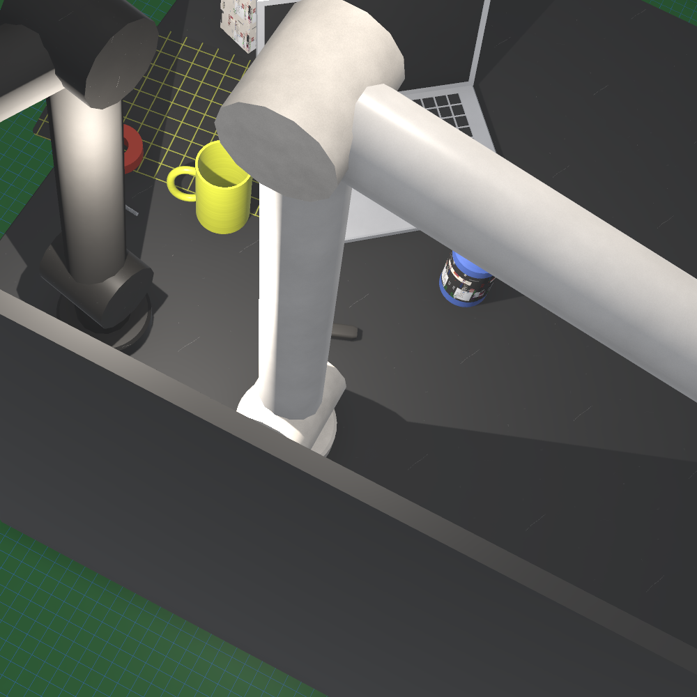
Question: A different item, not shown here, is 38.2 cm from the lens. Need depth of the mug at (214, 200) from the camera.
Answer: Depth: 139.7 cm.

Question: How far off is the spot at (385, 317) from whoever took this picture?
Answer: That's 145.6 cm.

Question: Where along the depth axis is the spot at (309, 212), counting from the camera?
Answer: 83.4 cm.

